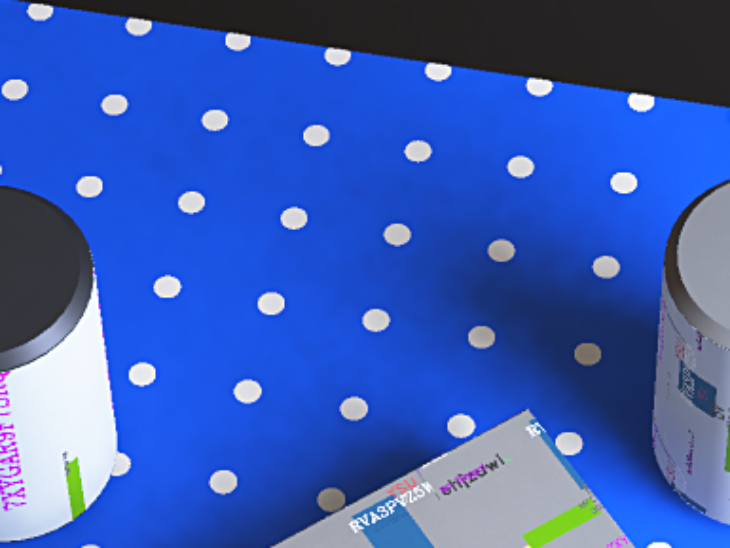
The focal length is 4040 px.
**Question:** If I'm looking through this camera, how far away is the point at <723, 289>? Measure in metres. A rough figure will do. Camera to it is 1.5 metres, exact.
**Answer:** 1.5 metres

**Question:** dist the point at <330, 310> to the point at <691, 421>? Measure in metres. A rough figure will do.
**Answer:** 0.2 metres

